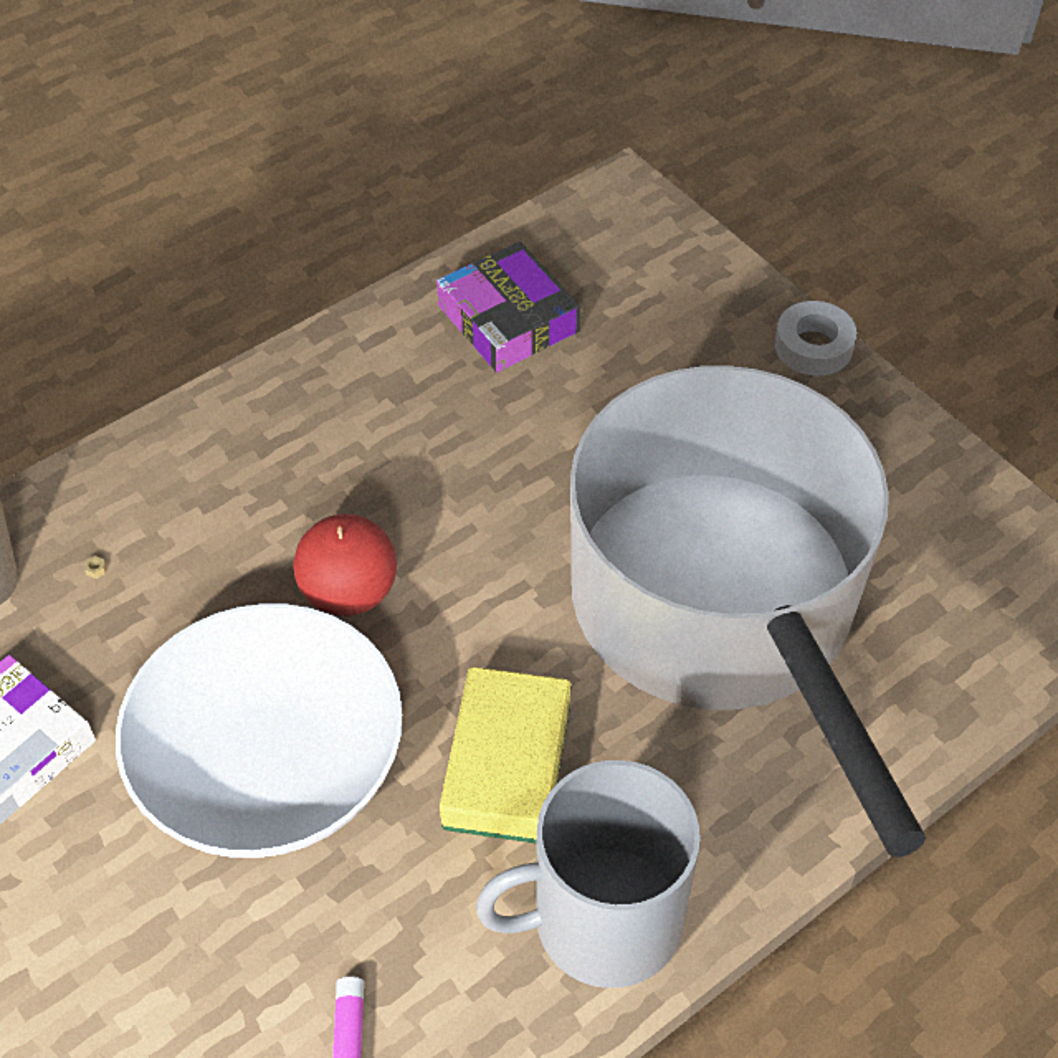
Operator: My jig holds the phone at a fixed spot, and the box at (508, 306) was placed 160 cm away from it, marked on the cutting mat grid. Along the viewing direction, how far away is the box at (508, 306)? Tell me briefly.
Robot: 160 cm.
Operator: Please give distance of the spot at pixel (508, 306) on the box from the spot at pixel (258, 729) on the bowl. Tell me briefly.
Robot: Straight line: 49.9 cm.
